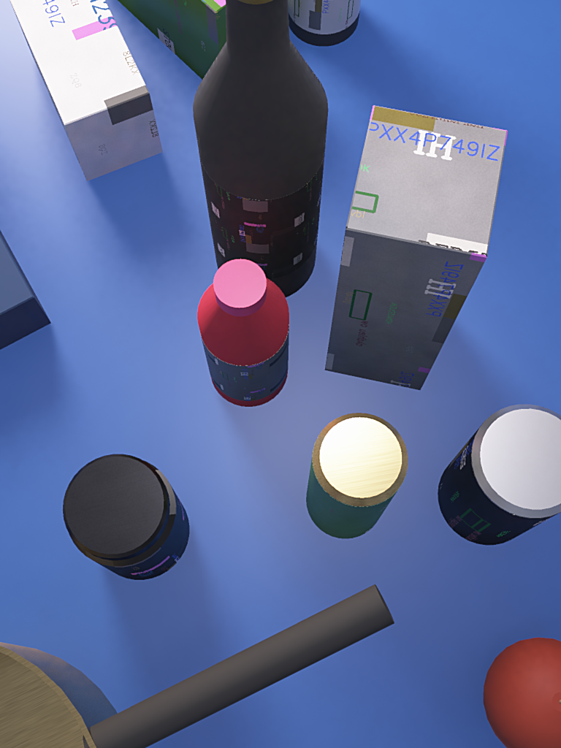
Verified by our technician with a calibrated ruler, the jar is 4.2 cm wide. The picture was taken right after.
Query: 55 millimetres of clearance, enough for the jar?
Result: yes
